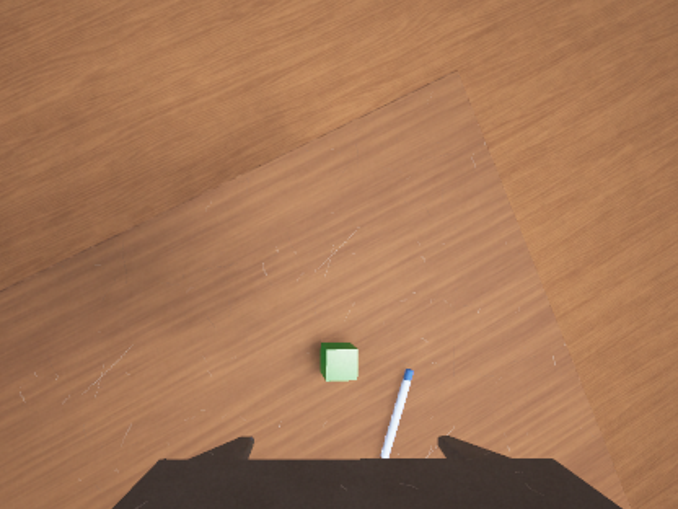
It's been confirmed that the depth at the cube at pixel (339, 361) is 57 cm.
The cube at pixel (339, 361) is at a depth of 57 cm.
